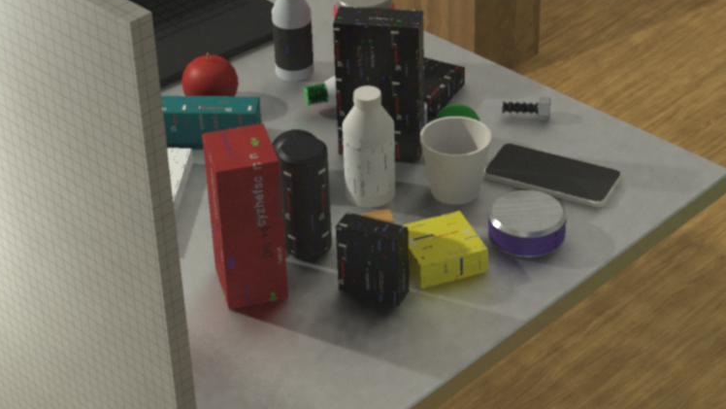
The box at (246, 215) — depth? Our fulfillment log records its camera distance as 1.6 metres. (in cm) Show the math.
Distance = 160.0 cm (as stated)
Answer: 160.0 cm
